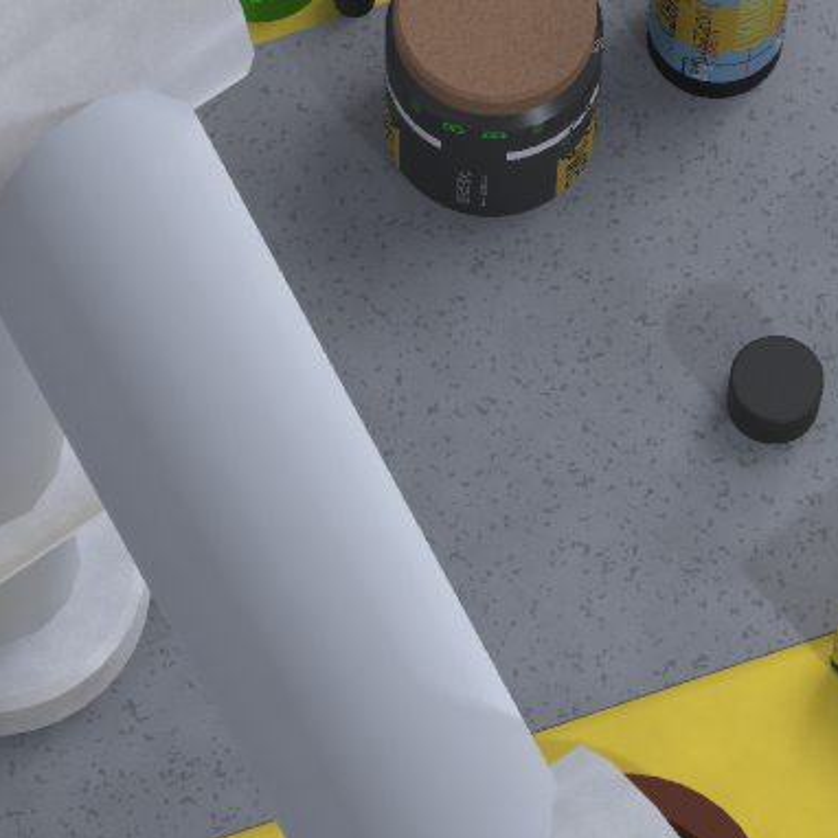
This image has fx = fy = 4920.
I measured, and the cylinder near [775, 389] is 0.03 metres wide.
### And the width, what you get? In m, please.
0.03 metres

